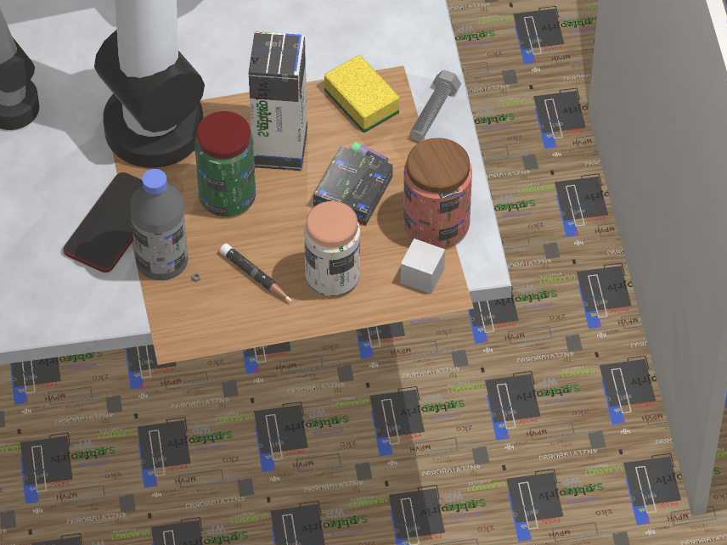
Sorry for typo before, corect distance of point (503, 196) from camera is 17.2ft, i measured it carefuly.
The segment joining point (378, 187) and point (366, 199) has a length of 0.1ft.
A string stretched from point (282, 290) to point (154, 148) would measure 1ft.
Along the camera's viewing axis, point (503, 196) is 17.2ft out.
